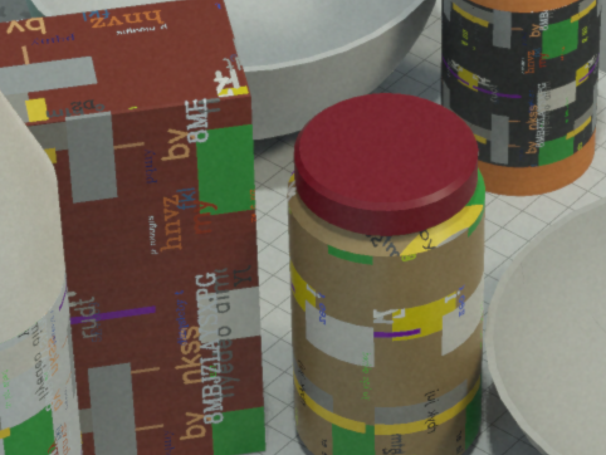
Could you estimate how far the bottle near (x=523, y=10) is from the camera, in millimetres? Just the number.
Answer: 1294
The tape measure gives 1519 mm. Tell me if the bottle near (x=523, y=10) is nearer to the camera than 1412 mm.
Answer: No
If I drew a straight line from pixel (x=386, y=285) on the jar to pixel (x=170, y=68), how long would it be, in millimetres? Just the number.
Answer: 124
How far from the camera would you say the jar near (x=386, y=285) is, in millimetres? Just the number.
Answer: 1367
